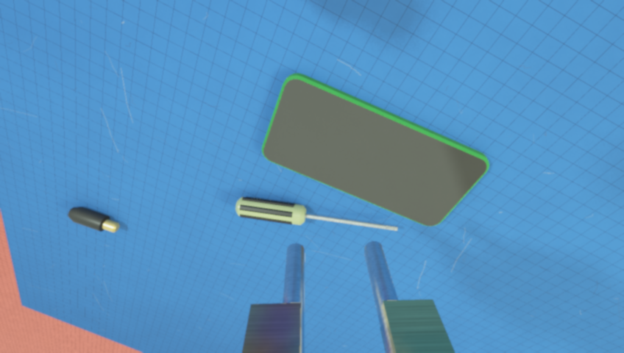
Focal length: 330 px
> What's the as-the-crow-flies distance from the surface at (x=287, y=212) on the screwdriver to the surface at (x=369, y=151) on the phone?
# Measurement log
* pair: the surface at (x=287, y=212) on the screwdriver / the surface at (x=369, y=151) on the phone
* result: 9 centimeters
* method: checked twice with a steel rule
9 centimeters.
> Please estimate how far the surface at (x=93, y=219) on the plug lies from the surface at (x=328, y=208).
24.6 centimeters.
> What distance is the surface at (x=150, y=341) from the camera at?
52.3 centimeters.
